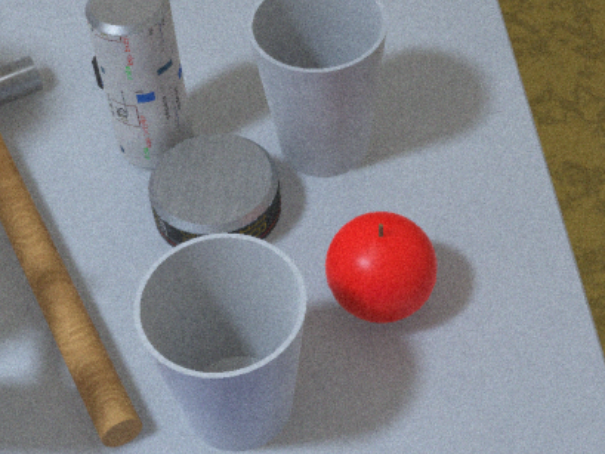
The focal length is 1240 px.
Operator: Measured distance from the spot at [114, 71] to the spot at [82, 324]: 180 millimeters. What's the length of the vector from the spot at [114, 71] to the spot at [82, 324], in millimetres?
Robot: 180 millimeters
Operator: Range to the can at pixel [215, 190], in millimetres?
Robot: 894 millimeters
